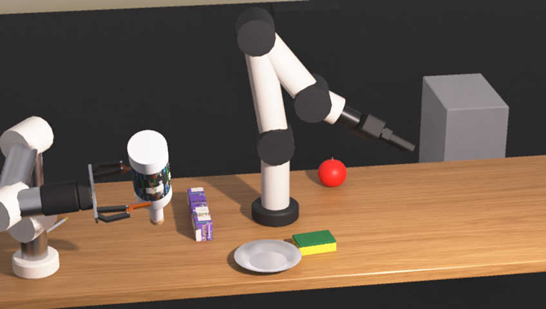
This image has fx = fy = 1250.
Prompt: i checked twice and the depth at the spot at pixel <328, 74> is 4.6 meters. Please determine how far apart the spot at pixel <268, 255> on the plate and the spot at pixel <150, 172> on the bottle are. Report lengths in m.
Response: 0.45

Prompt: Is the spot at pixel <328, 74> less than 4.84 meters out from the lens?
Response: Yes

